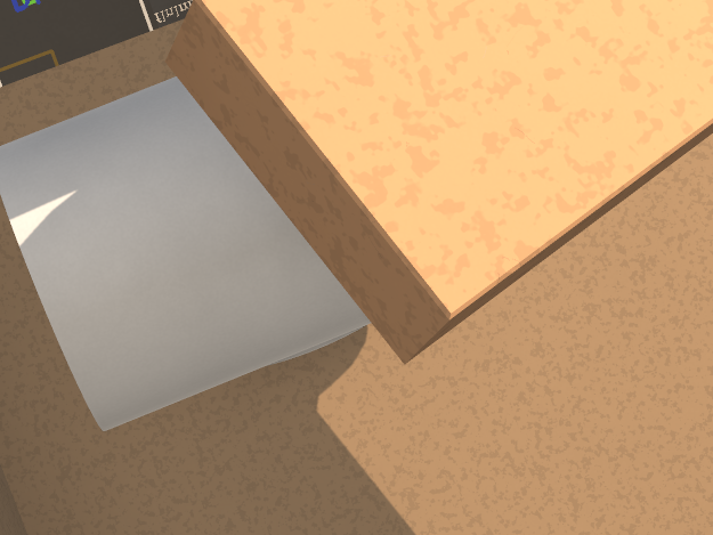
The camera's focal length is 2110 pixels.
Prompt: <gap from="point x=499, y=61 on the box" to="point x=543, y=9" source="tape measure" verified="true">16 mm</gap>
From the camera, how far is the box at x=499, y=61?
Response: Approx. 416 mm

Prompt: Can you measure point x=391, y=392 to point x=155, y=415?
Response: Approx. 60 mm

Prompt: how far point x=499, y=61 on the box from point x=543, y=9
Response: 16 mm

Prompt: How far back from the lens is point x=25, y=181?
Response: Approx. 447 mm

